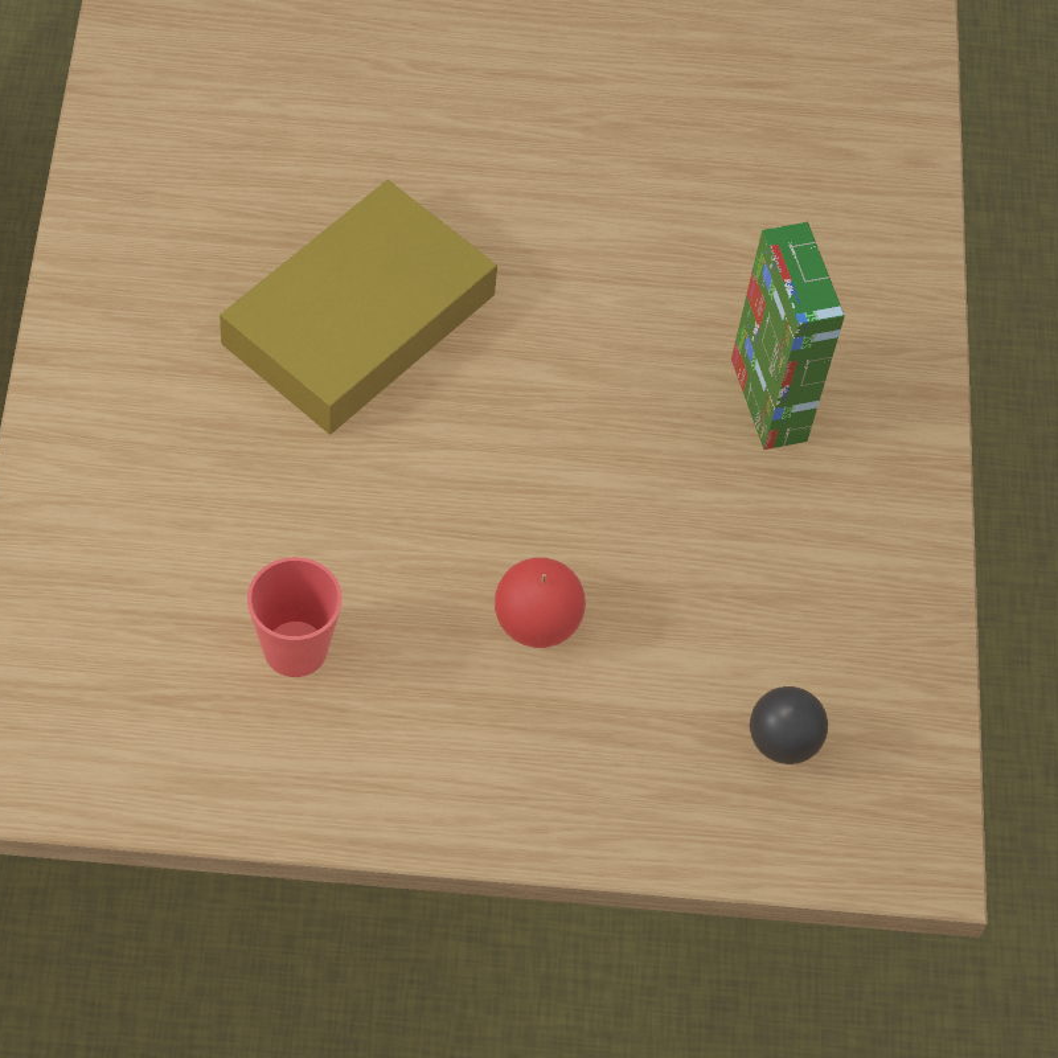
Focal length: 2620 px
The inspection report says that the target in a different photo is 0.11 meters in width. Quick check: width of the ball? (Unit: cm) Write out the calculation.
Distance ≈ 188.3 cm
Edge pixels: (750, 725), (827, 725)
Span in pixels = 827 - 750 = 77 px
Actual span = distance * span in pixels / focal length = 188.3 * 77 / 2620 = 5.5 cm
